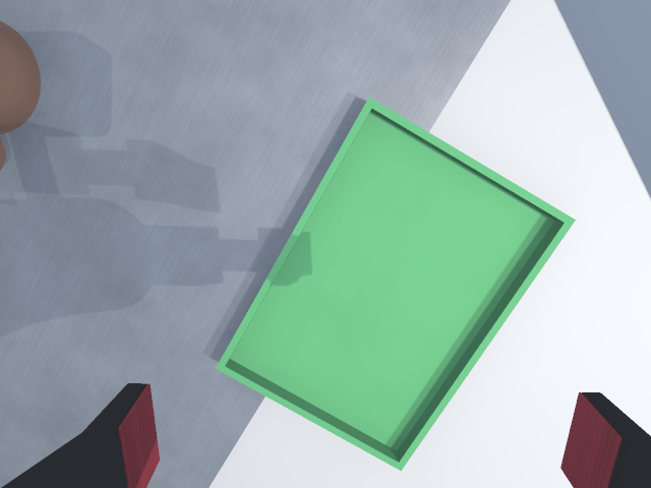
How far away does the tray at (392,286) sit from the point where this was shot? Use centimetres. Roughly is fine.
Looks like 26 centimeters.
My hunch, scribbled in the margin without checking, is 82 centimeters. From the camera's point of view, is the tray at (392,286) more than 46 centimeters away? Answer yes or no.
No.
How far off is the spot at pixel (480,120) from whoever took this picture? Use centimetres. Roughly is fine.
Approximately 24 centimeters.
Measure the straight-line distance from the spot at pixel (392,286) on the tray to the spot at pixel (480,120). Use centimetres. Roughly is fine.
11 centimeters
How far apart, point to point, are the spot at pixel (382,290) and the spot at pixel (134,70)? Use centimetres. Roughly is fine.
Around 20 centimeters.
